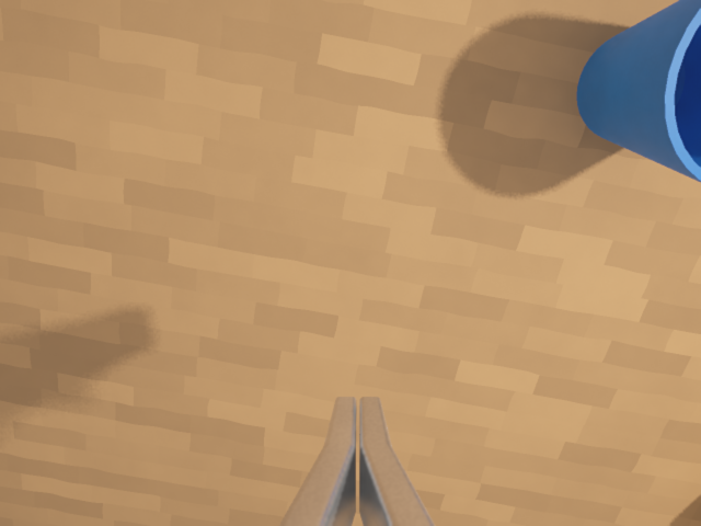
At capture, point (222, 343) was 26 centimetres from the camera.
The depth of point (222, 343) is 26 centimetres.
